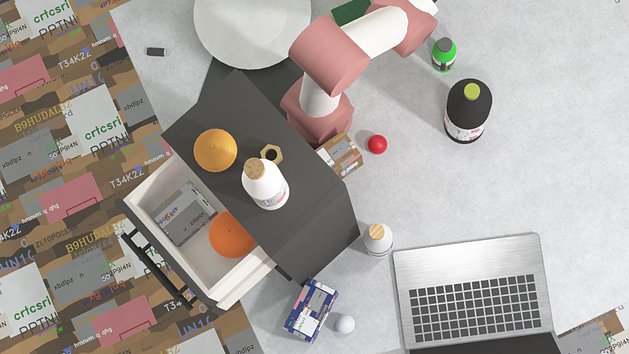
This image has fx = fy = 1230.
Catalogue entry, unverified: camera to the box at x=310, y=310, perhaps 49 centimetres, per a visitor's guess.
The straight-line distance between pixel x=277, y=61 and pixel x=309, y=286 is 51 centimetres.
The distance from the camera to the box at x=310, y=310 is 253 centimetres.
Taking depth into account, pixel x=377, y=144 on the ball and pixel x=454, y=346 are 45 centimetres apart.
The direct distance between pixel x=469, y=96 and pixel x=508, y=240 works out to 40 centimetres.
